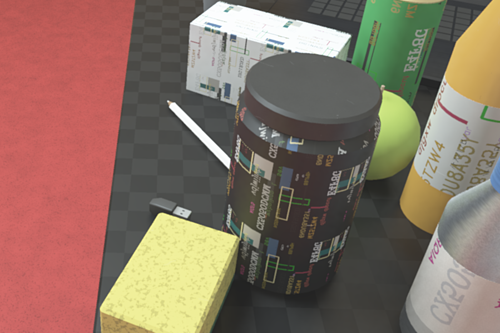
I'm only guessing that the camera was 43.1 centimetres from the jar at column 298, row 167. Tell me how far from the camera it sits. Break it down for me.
Actual size ≈ 8.0 cm
Endpoints: (231, 152), (361, 192)
Size in the image = √((361 − 231)² + (192 − 152)²) = 136 px
Focal length ≈ 580 px
Distance = focal length × actual size ÷ size in the image = 580 × 8.0 ÷ 136 = 34.1 cm
